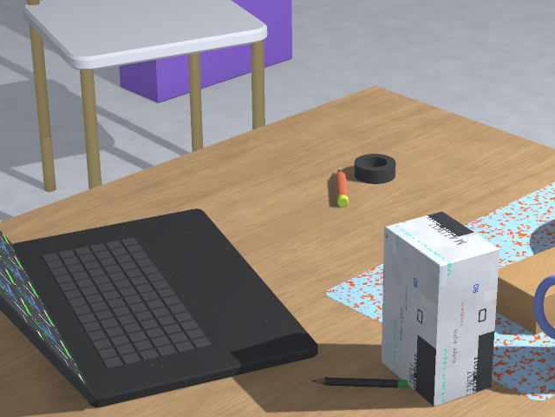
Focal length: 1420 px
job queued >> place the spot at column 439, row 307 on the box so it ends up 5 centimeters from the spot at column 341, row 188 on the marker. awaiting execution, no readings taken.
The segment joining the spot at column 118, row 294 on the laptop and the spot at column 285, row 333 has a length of 20 centimeters.
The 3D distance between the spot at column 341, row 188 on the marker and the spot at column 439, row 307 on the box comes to 48 centimeters.
